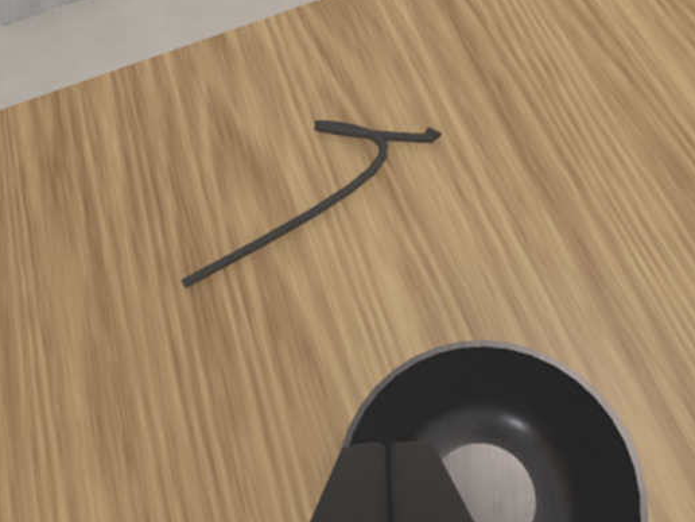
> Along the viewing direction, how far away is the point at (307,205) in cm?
40.5
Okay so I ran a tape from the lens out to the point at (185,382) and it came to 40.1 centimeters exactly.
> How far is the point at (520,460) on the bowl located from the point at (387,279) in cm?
13.6
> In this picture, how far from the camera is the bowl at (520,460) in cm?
34.7
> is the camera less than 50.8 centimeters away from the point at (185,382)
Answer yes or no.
yes
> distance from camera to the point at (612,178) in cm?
41.7
